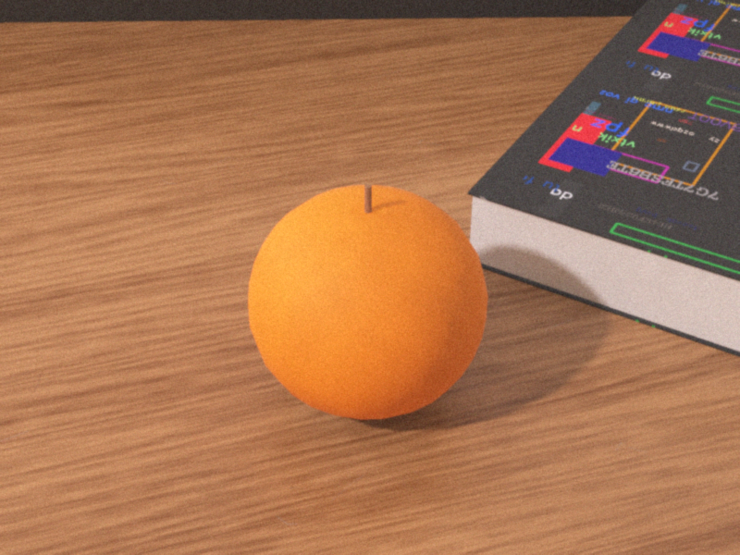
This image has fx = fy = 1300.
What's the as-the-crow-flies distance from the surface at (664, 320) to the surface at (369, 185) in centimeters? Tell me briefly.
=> The Euclidean distance from the surface at (664, 320) to the surface at (369, 185) measures 14.5 centimetres.
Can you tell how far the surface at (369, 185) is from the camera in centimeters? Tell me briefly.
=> The surface at (369, 185) is at a depth of 42.5 centimetres.
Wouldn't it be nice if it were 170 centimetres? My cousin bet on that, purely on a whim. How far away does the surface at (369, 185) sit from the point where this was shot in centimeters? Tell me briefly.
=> Measured from the camera, the surface at (369, 185) is 42.5 centimetres away.
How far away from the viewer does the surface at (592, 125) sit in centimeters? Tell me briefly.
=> The camera sees the surface at (592, 125) at a depth of 55.6 centimetres.
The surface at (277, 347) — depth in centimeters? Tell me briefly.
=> The surface at (277, 347) is at a depth of 42.9 centimetres.
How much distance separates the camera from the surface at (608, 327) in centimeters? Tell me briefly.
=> Seen from the camera, the surface at (608, 327) lies at a depth of 50.3 centimetres.
